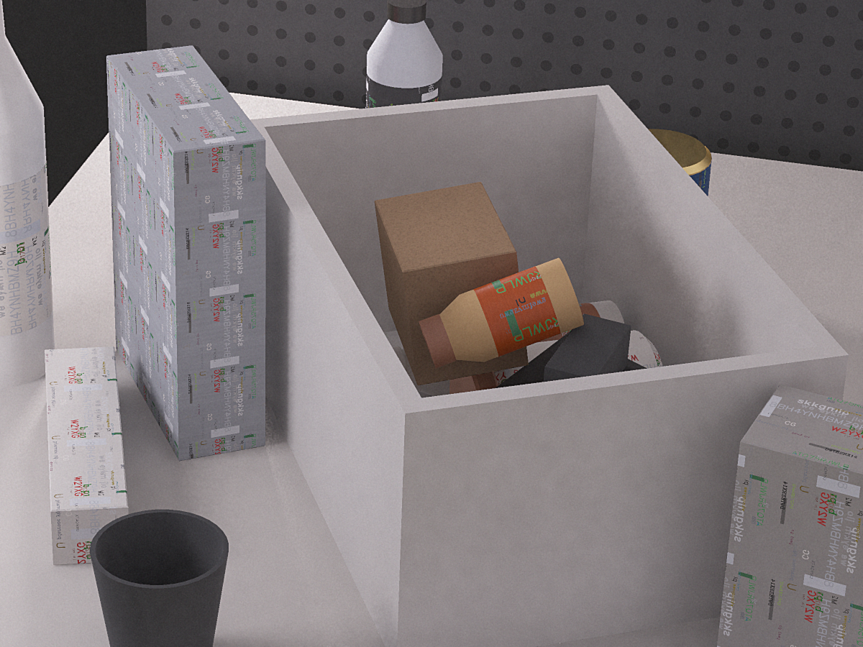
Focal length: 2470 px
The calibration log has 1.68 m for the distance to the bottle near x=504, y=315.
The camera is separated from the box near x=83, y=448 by 1.74 m.
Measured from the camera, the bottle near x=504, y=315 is 1.68 m away.
